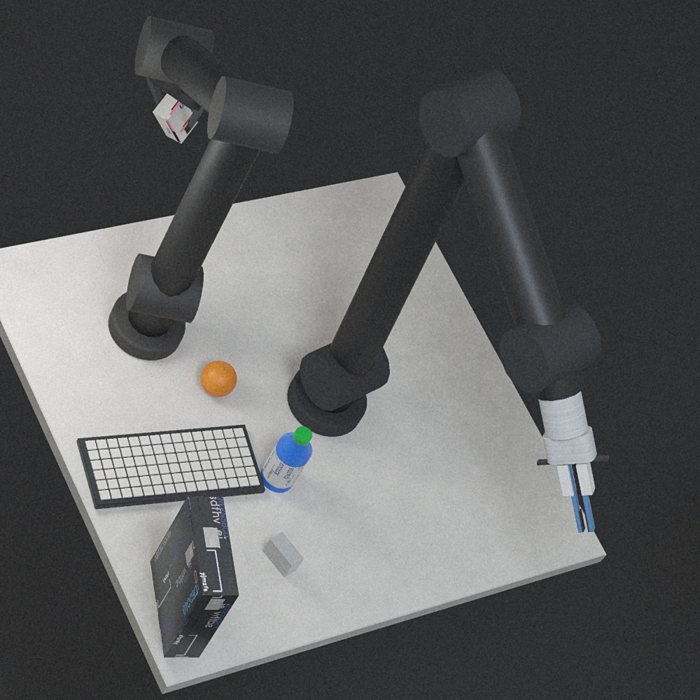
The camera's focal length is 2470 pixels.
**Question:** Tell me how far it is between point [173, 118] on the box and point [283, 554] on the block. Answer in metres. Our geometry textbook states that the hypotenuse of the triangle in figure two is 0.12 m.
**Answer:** It comes to 0.82 m.

